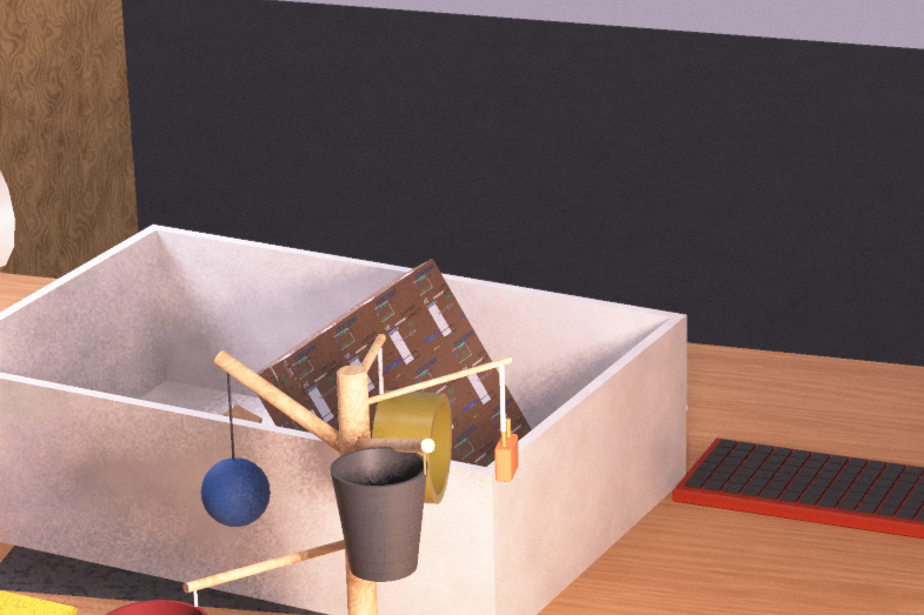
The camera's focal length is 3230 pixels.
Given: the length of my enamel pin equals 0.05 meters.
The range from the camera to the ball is 2.62 meters.
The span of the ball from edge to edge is 0.06 meters.
